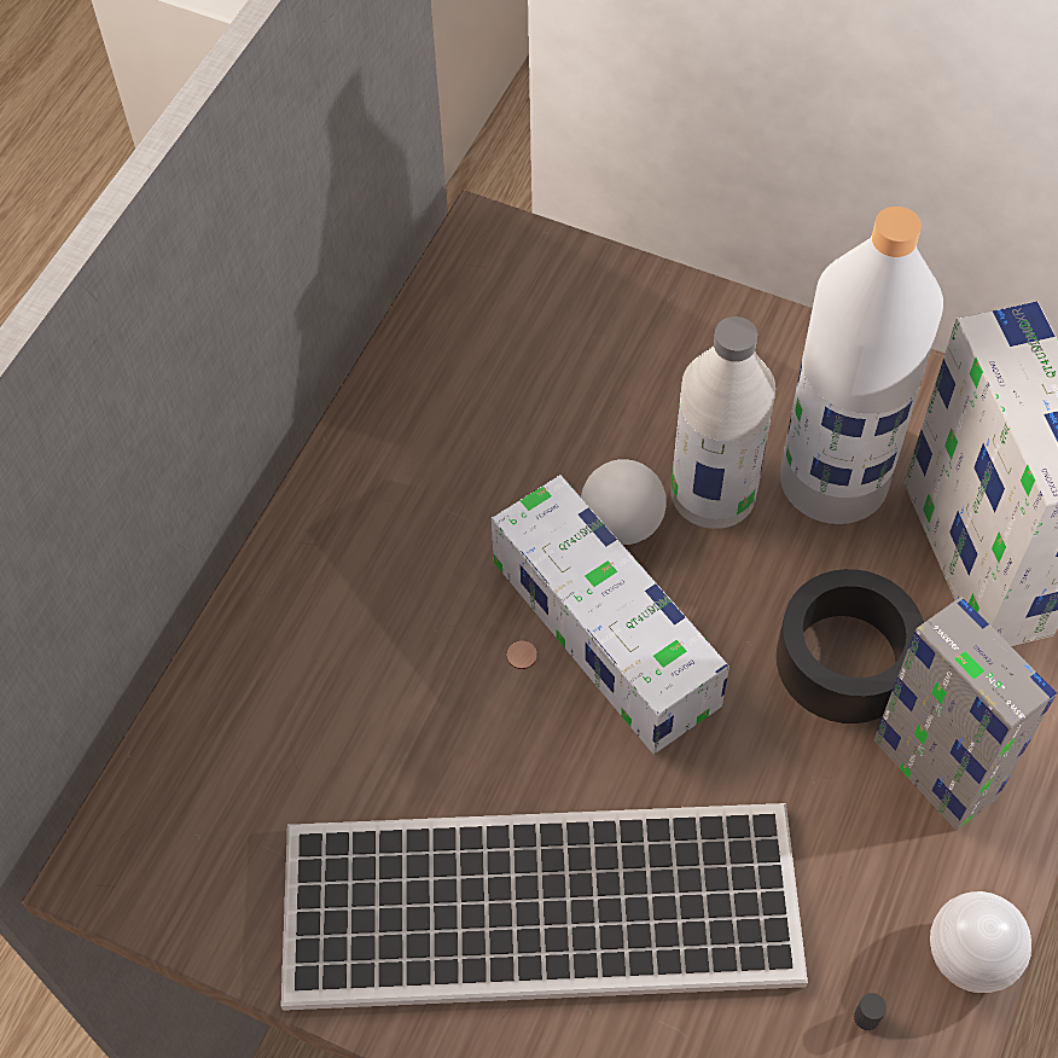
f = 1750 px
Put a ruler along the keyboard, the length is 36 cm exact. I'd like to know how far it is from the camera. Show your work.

Physical span = 36.0 cm (as stated)
Edge pixels: (284, 917), (796, 894)
Span in pixels = √((796 − 284)² + (917 − 894)²) = 513 px
Distance from the camera = focal length × physical span ÷ span in pixels = 1750 × 36.0 ÷ 513 = 122.8 cm
